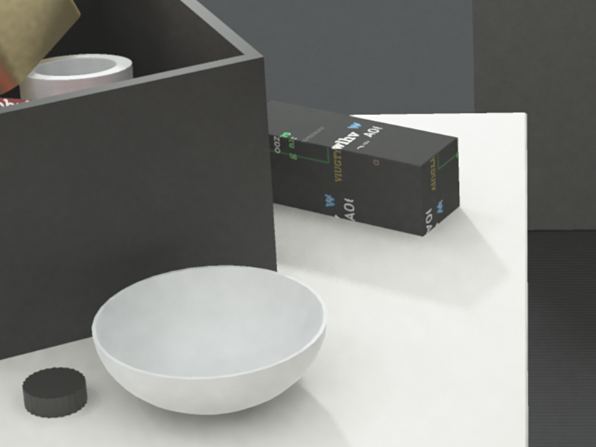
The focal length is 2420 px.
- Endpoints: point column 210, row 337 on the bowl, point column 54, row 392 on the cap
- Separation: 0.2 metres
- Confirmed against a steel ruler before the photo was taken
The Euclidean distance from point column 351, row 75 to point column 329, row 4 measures 0.51 metres.
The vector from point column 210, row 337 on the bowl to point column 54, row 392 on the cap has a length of 0.2 metres.
